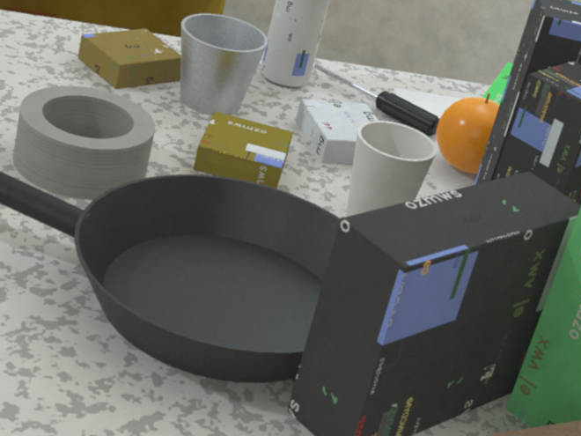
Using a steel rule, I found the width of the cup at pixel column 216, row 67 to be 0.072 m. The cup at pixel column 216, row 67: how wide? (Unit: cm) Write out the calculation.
Actual span ≈ 7.2 cm, as given
There's nothing to calculate: the width is 7.2 cm.
